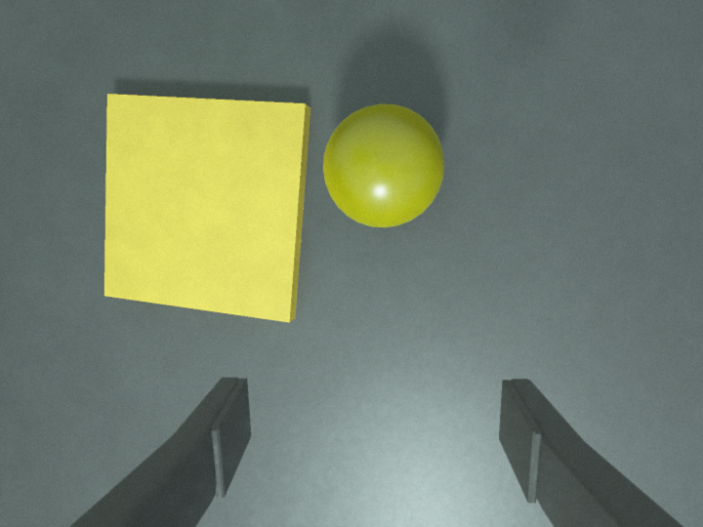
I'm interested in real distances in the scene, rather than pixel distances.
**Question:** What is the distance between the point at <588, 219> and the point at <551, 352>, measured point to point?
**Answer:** 63 mm

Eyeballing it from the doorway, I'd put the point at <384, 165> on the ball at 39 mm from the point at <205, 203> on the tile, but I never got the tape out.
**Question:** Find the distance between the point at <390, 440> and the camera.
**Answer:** 232 mm

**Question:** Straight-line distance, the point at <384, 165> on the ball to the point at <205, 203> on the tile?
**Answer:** 104 mm

